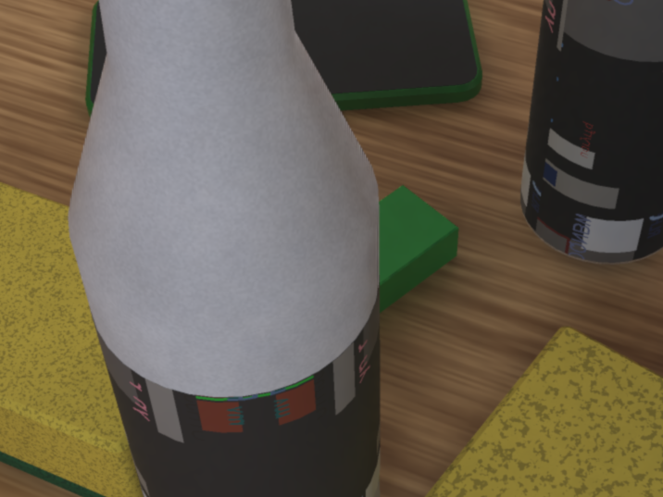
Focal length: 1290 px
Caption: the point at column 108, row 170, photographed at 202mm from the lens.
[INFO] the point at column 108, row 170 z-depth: 202mm
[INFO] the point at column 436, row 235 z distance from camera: 365mm
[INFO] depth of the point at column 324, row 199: 206mm
